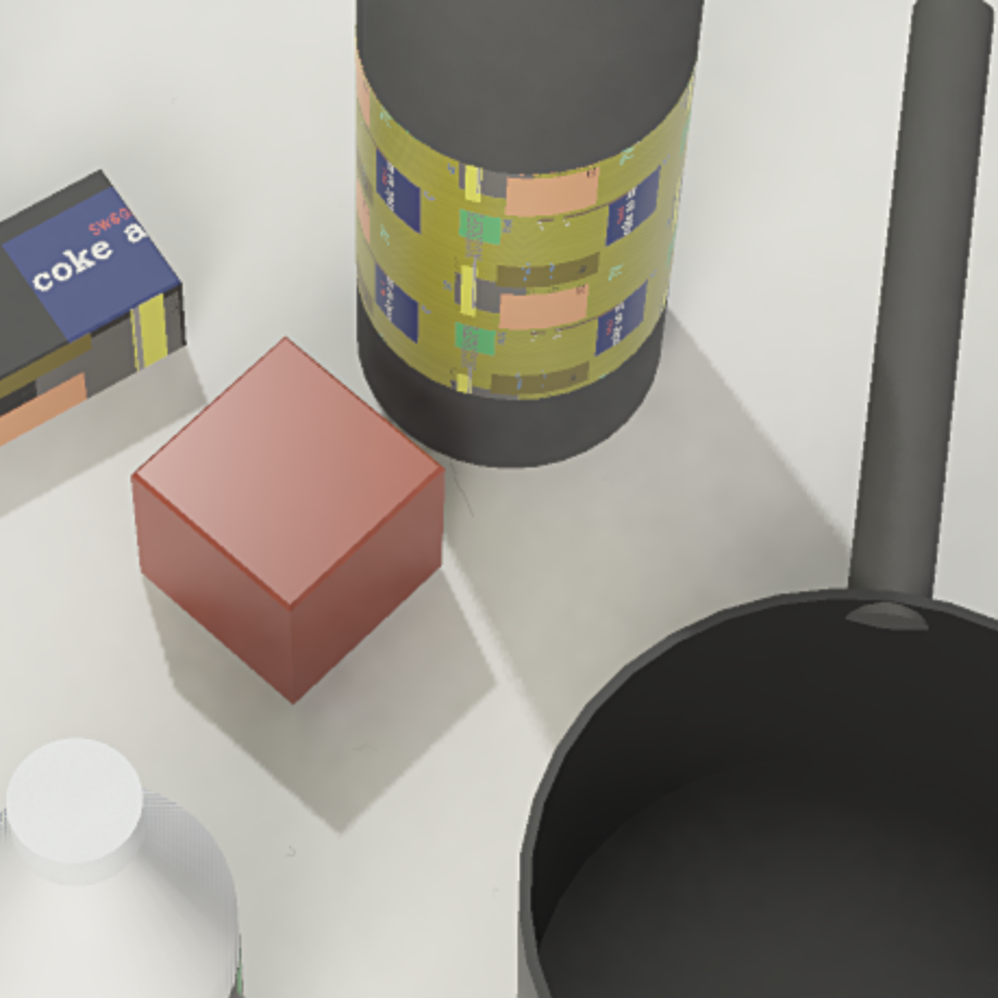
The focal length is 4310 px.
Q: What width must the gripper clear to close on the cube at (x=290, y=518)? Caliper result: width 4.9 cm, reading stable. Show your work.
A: Real size = 4.9 cm (from the question)
So the width is 4.9 cm.
